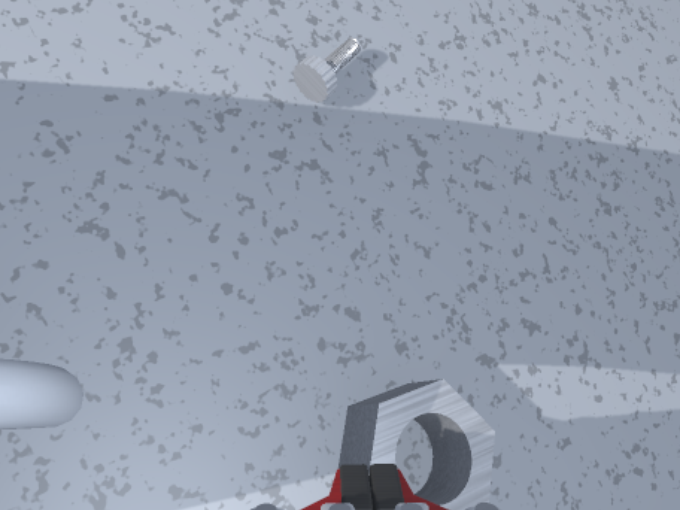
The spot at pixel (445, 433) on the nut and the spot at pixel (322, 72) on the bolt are 12cm apart.
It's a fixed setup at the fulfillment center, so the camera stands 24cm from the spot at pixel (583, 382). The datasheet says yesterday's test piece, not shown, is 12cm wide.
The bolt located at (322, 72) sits 21cm from the camera.
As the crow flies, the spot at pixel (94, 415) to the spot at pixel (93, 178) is 6cm.
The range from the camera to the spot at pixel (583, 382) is 24cm.
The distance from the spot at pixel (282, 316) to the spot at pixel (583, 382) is 11cm.
